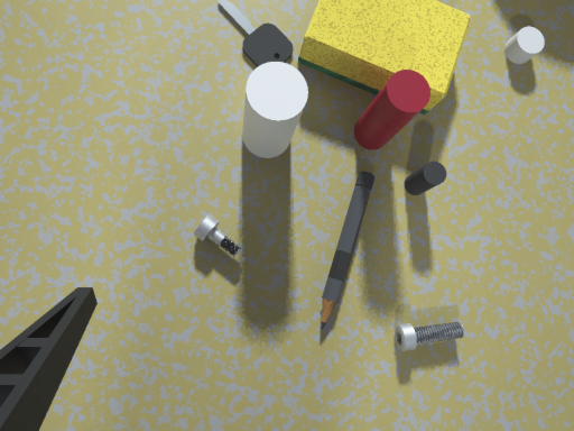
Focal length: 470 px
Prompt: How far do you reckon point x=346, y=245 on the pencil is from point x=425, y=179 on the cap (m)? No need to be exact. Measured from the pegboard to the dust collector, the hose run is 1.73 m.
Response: Taking depth into account, point x=346, y=245 on the pencil and point x=425, y=179 on the cap are 0.06 m apart.

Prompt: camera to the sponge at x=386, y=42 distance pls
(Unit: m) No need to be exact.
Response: The z-distance from the camera to the sponge at x=386, y=42 is 0.28 m.

